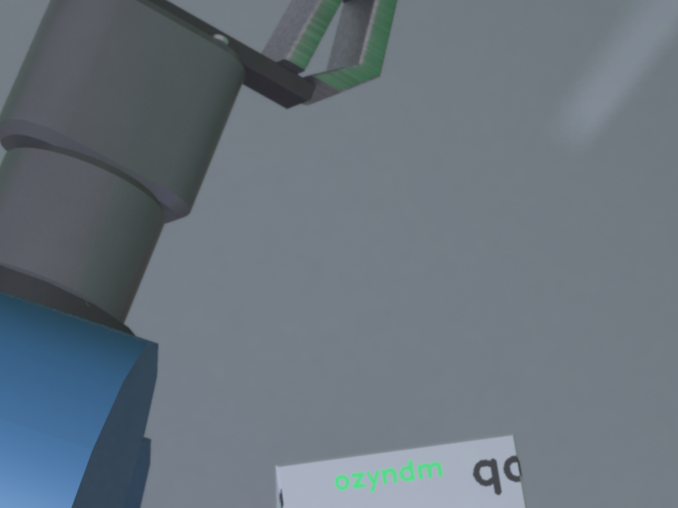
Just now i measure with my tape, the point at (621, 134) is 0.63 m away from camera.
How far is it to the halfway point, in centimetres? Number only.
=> 31.5
